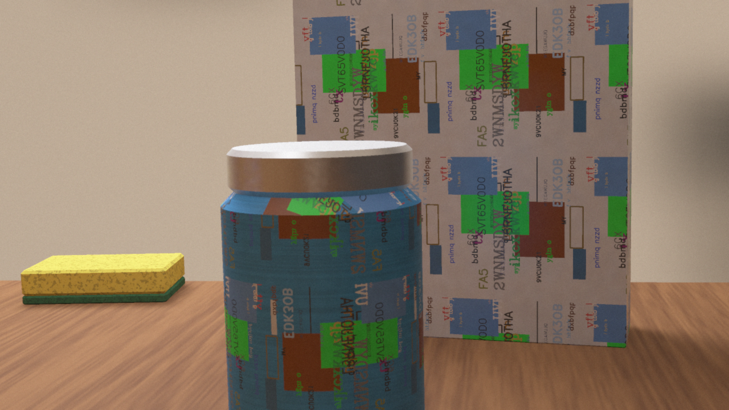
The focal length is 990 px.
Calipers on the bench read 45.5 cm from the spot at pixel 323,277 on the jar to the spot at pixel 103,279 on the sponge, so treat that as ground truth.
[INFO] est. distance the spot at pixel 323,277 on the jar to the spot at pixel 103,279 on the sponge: 45.5 cm
